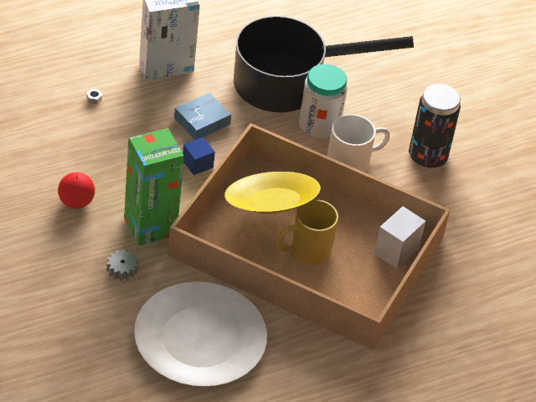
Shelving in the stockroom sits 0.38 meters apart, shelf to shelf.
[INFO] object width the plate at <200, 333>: 0.22 meters
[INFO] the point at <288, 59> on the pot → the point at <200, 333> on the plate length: 0.71 meters
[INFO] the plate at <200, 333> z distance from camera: 3.09 meters
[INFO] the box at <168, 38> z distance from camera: 3.44 meters
